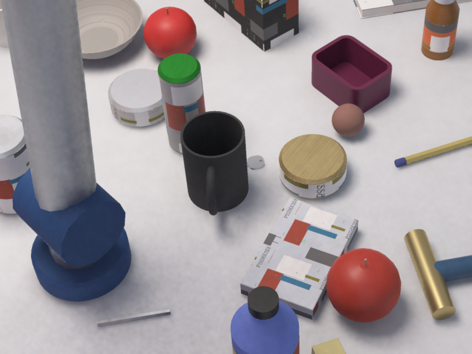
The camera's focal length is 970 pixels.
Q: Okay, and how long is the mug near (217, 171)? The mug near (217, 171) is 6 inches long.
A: 6 inches.
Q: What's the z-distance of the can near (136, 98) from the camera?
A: Around 62.3 inches.
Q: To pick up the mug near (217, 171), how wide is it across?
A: Around 3.6 inches.
